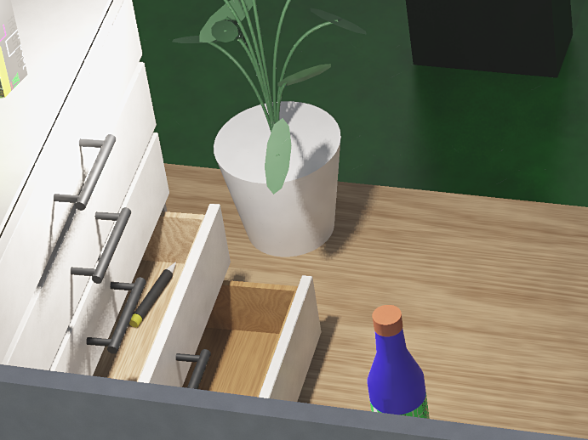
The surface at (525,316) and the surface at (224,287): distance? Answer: approximately 0.34 m
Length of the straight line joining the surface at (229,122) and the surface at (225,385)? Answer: approximately 0.34 m
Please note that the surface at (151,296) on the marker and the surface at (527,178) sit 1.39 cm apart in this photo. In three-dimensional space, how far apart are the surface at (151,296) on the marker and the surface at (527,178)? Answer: About 1.39 m, going by the photo. Is 1.39 cm a typo?
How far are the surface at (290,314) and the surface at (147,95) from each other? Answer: approximately 0.3 m
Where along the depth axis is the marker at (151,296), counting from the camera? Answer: approximately 3.22 m
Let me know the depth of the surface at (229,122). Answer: approximately 3.41 m
